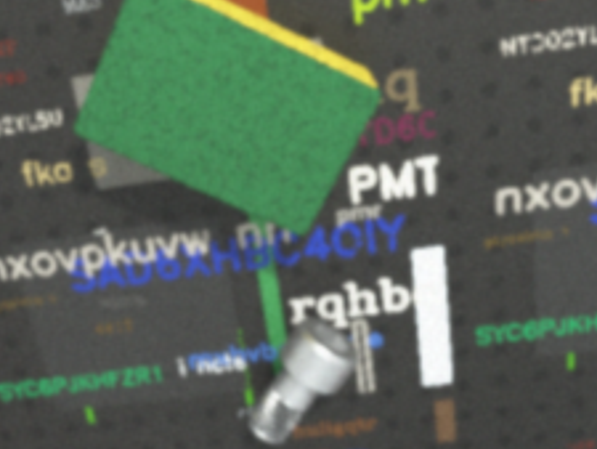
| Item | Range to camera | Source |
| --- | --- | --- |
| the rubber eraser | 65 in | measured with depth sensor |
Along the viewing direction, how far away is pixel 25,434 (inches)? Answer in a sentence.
Pixel 25,434 sits about 15.2 in away.
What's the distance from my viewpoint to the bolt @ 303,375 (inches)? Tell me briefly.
Somewhere near 13.5 in.
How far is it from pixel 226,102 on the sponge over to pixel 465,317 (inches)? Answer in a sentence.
I get 6.1 in.
